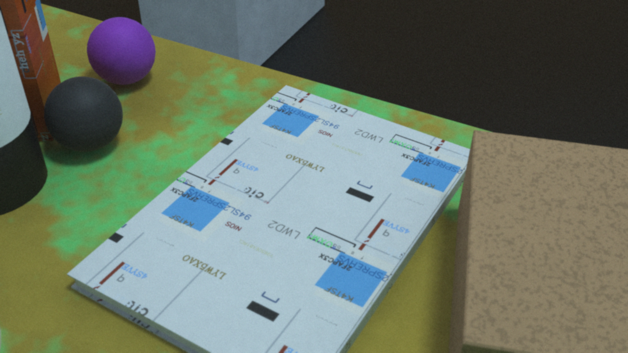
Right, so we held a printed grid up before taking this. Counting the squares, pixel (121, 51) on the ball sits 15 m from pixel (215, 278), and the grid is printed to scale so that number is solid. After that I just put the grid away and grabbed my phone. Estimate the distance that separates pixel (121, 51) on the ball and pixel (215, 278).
That 15 m doesn't fit this picture. I'd estimate 0.181 m.
